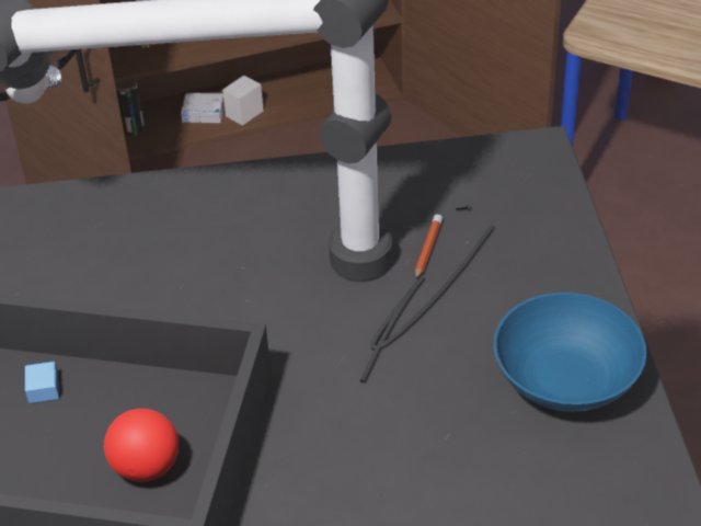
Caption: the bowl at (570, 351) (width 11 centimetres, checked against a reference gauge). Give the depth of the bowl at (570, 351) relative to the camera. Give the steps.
Physical size = 11.0 cm (your figure)
Edge pixels: (495, 352), (645, 352)
Size in the image = 645 - 495 = 150 px
Focal length ≈ 1430 px
Depth = focal length * physical size / size in the image = 1430 * 11.0 / 150 = 104.9 cm
